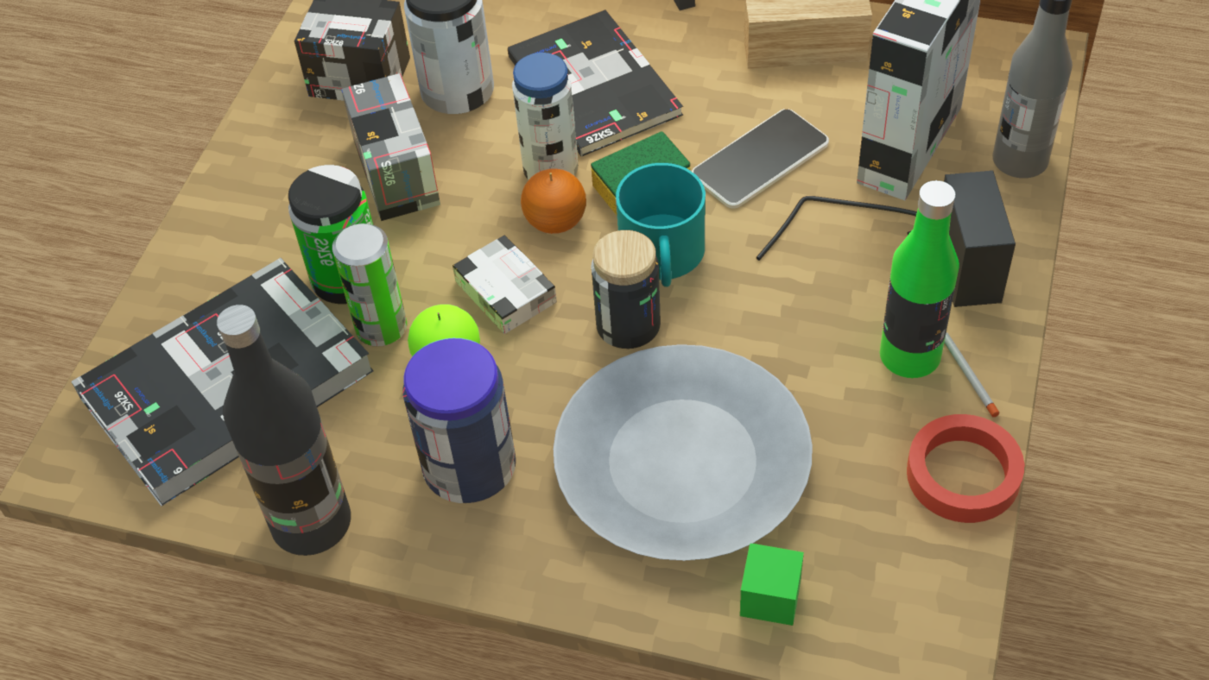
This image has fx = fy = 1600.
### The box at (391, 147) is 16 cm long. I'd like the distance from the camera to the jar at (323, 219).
approx. 163 cm

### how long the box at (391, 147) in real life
16 cm

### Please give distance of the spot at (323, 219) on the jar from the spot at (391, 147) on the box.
approx. 17 cm

